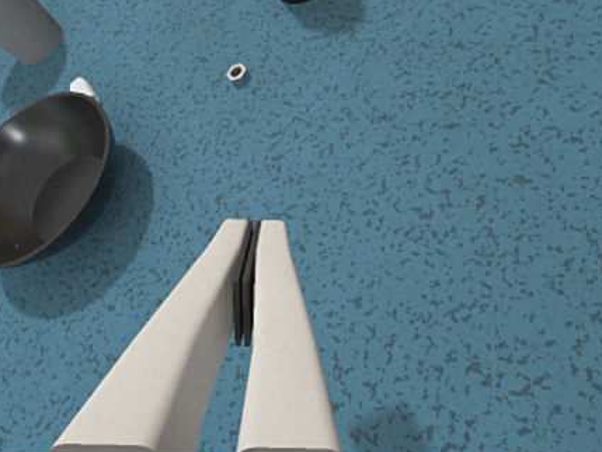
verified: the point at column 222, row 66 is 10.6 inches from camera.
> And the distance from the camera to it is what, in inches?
10.6 inches
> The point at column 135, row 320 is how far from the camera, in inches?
8.6 inches
